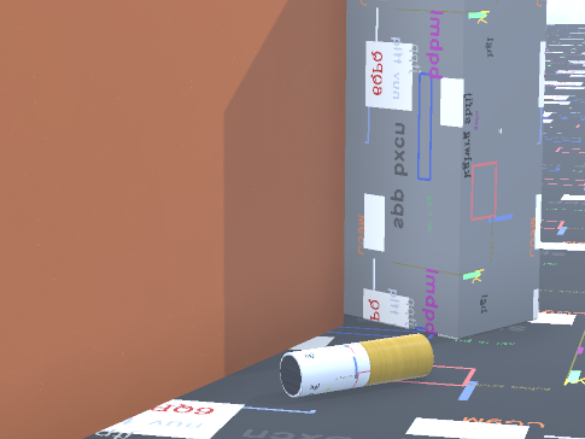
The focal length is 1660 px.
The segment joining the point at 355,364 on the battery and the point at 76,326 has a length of 12.7 cm.
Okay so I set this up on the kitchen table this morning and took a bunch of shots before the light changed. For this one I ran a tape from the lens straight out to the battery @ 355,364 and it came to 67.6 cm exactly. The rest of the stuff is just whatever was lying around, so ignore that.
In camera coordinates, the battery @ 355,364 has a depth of 67.6 cm.
